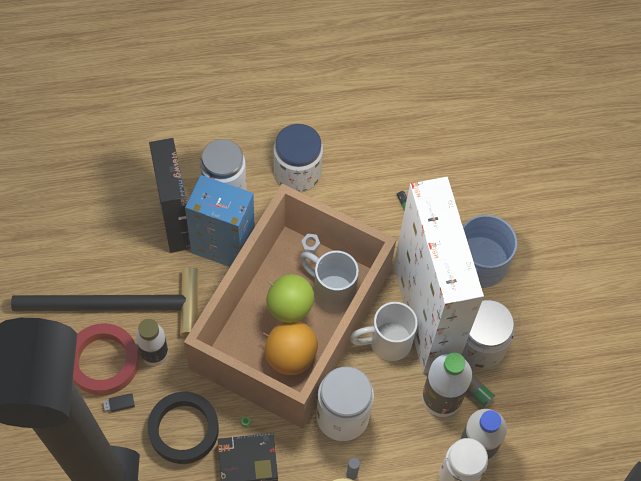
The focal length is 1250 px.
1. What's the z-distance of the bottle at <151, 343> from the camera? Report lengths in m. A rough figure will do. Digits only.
1.9
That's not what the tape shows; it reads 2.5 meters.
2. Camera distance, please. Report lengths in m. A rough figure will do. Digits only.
2.5
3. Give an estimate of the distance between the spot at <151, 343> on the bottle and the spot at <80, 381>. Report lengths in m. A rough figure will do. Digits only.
0.2
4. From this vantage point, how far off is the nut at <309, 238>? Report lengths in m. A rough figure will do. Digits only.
2.6
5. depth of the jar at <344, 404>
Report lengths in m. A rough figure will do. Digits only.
2.4
